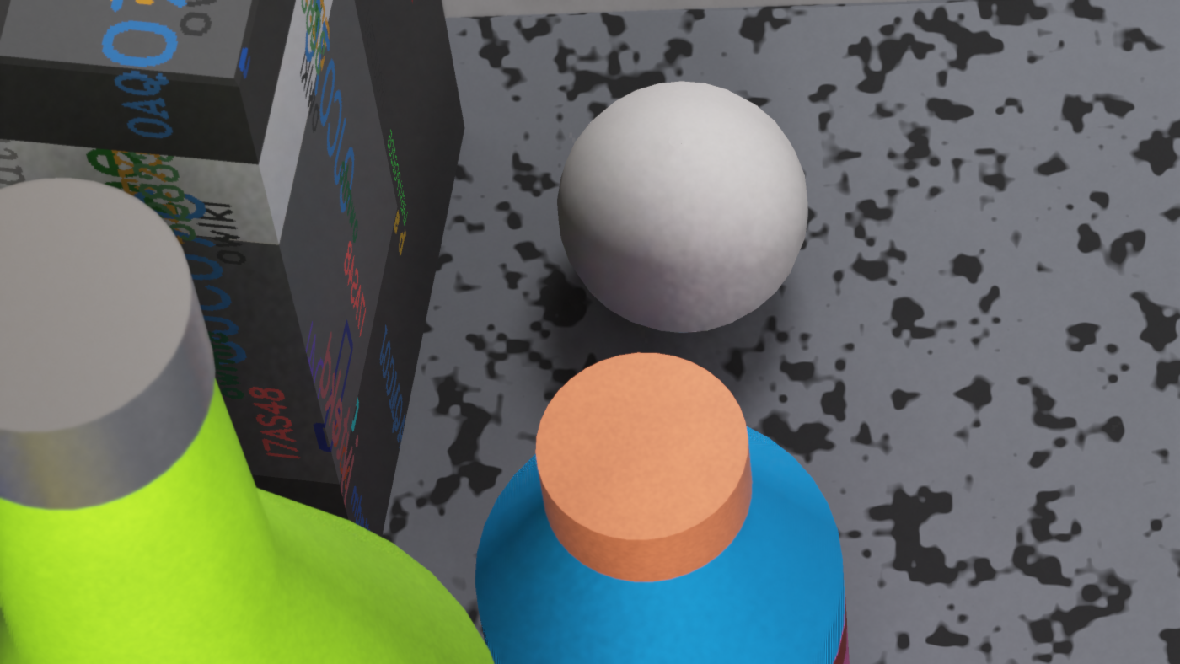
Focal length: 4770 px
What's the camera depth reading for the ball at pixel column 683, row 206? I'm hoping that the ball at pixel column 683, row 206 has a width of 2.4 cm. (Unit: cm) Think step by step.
True size ≈ 4.2 cm
Opposite edges: (559, 219), (806, 194)
Size in the image = sqrt((806 - 559)^2 + (219 - 194)^2) = 248 px
Depth = focal length * true size / size in the image = 4770 * 4.2 / 248 = 80.8 cm
